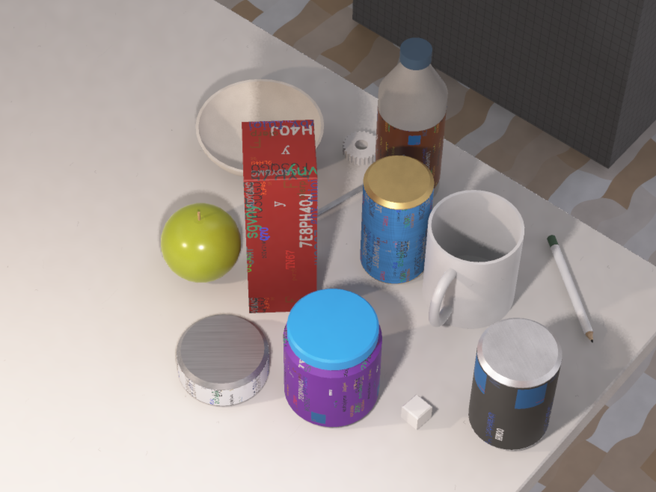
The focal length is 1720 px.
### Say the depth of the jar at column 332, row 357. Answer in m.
1.49 m

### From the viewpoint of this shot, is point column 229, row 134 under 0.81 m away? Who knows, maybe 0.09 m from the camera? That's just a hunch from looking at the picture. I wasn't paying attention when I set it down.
Nope

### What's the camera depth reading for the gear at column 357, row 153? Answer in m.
1.76 m

